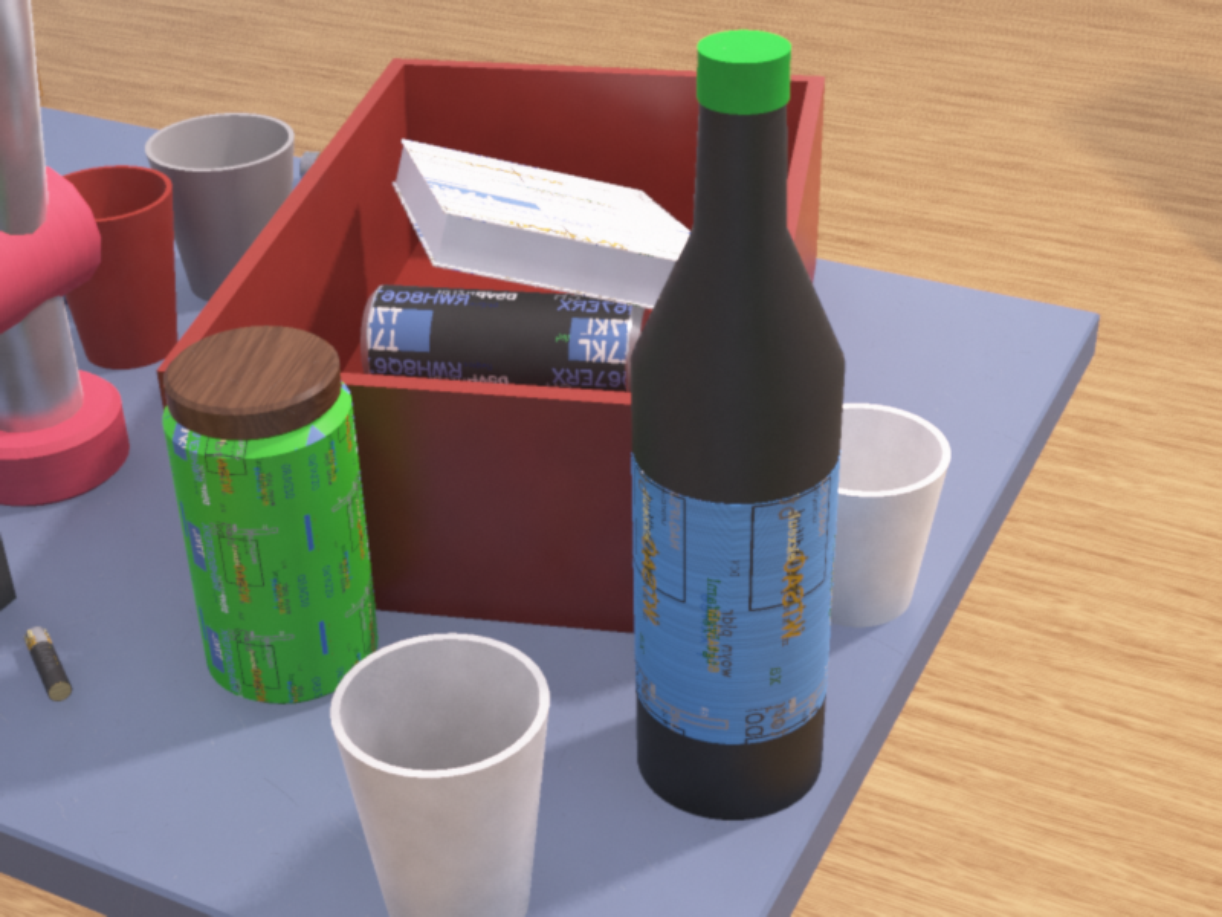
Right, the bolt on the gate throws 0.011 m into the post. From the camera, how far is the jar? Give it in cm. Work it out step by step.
True span ≈ 16.0 cm
Edges: (244, 327), (298, 702)
Span in pixels = √((298 - 244)² + (702 - 327)²) = 379 px
Focal length ≈ 1790 px
Depth = focal length × true span / span in pixels = 1790 × 16.0 / 379 = 75.6 cm
